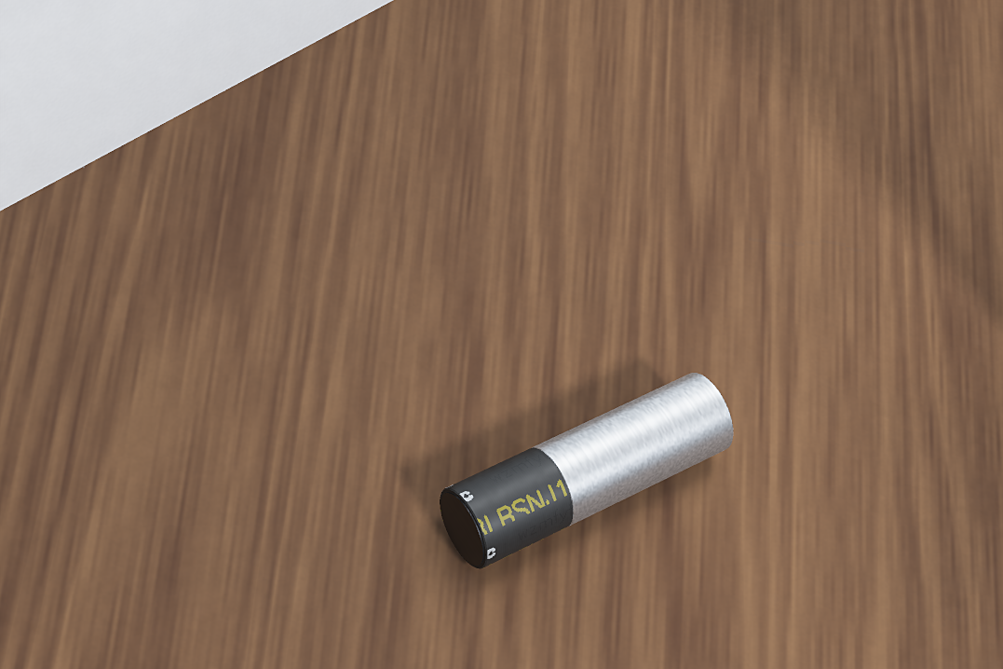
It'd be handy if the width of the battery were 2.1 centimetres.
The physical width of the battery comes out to 1.4 centimetres.
